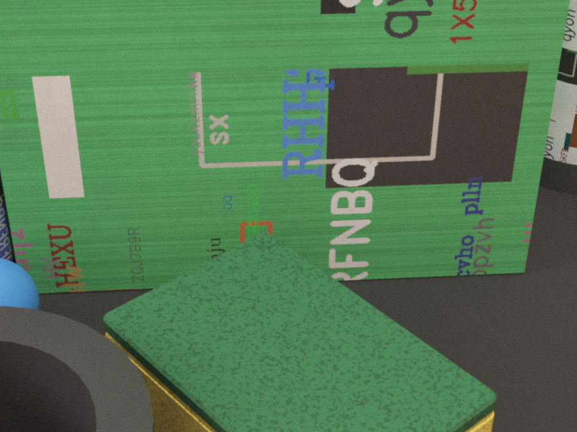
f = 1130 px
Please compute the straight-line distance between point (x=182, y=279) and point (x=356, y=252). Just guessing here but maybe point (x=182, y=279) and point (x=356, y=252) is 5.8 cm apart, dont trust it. 7.8 cm
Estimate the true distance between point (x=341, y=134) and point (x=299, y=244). 5 cm
